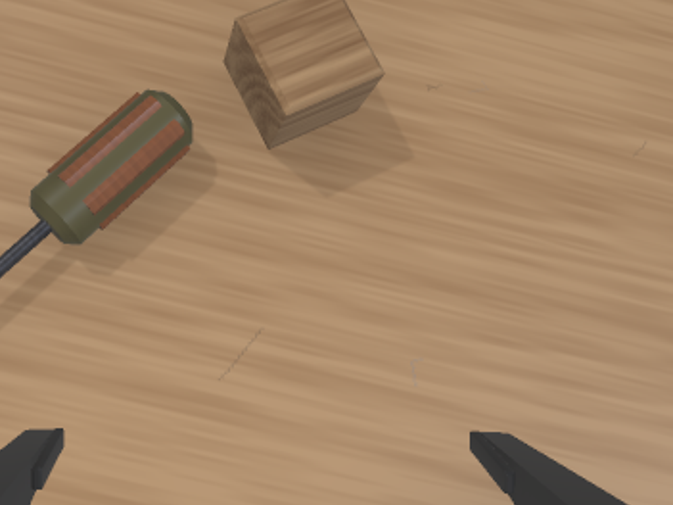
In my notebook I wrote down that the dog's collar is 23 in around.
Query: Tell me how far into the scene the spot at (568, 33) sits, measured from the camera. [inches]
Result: 10.8
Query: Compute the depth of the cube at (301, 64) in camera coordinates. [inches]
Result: 8.4
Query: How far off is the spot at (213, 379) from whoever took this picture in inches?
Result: 8.7
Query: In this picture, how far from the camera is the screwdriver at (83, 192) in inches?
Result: 8
